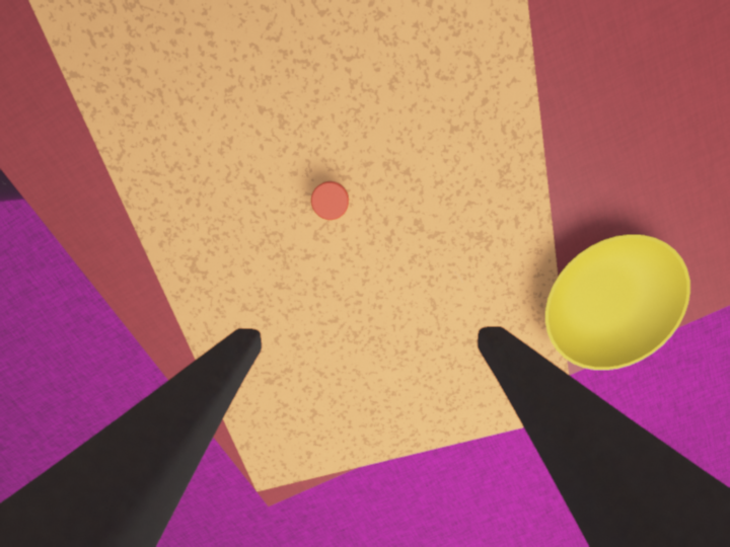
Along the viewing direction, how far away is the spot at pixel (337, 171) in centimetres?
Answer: ~33 cm
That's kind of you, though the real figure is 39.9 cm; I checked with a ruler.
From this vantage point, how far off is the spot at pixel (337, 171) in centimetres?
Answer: 39.9 cm
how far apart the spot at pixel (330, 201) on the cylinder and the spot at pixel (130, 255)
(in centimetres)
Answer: ~25.1 cm
